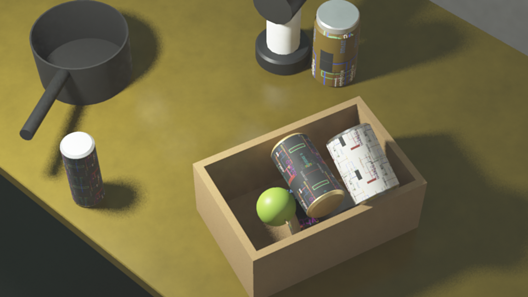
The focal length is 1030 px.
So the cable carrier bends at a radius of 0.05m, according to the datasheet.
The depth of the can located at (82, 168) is 1.59m.
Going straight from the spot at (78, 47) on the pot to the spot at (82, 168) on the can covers 0.38m.
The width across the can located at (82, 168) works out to 0.05m.
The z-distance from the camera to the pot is 1.88m.
